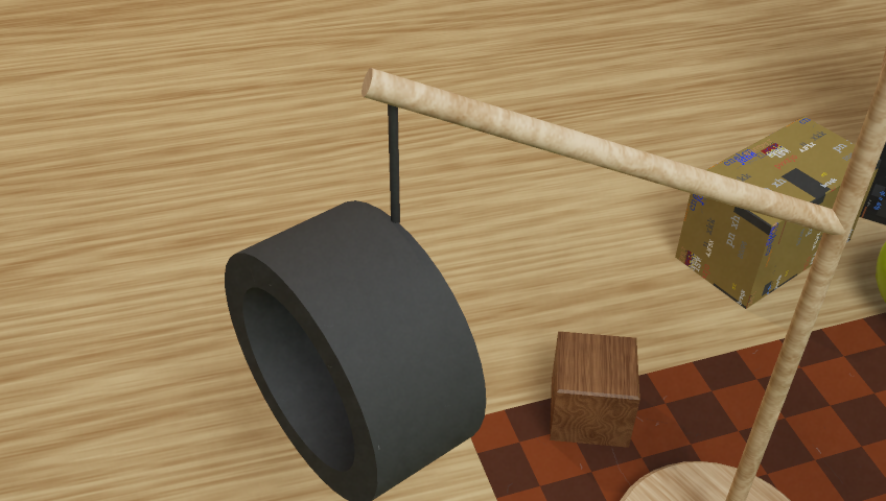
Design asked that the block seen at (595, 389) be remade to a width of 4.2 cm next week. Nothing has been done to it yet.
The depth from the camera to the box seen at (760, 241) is 66.3 cm.
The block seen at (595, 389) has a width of 5 cm.
